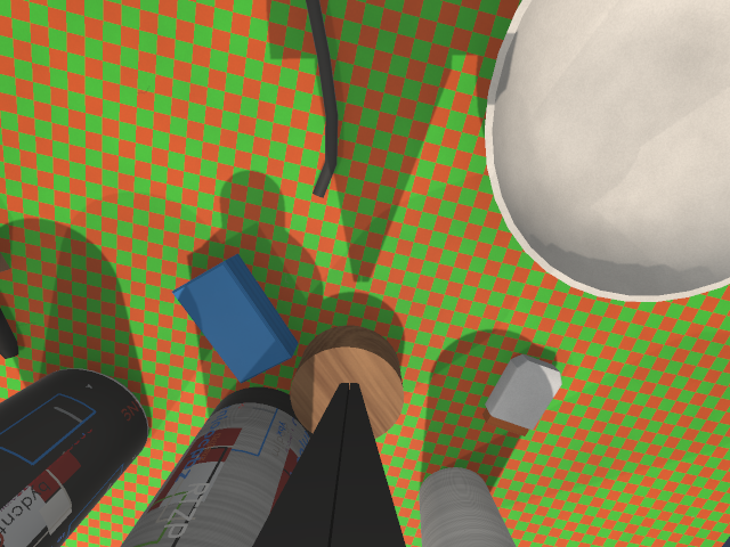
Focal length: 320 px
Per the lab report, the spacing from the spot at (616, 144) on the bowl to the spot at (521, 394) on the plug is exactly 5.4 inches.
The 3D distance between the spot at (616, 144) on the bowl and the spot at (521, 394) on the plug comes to 5.4 inches.
